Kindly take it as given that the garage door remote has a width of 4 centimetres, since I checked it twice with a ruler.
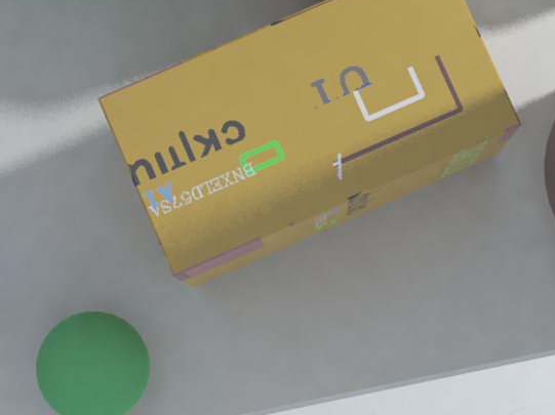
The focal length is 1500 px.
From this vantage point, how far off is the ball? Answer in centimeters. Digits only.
50.9
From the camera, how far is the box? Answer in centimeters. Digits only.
48.5
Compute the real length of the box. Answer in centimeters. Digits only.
12.2
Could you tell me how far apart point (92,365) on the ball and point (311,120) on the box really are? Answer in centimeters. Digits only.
11.4
